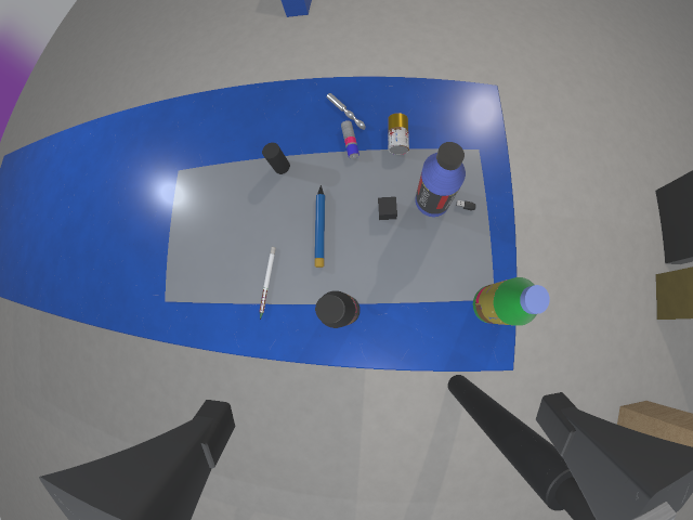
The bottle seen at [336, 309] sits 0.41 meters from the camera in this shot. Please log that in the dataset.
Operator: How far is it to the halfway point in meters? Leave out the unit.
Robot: 0.205
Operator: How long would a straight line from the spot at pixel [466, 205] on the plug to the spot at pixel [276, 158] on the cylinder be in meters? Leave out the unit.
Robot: 0.361
